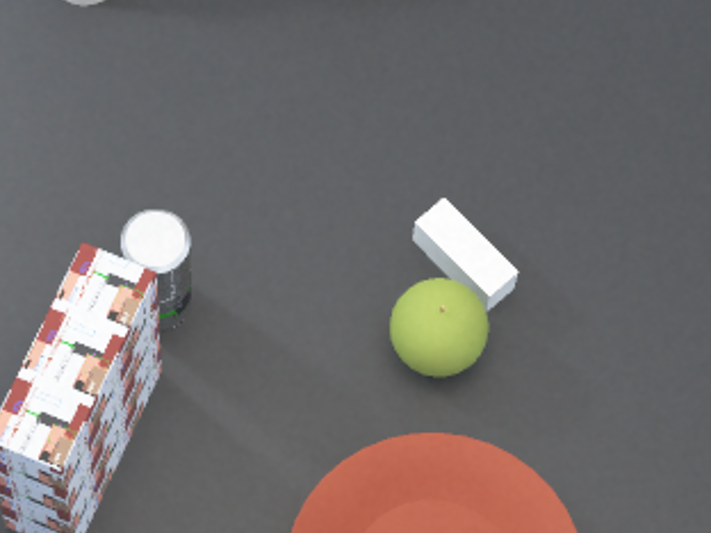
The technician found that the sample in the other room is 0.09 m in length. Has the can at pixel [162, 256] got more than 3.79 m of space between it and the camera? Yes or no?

no

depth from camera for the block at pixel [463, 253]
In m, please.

2.38

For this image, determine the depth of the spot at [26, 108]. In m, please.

2.45

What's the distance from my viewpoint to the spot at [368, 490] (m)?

2.33

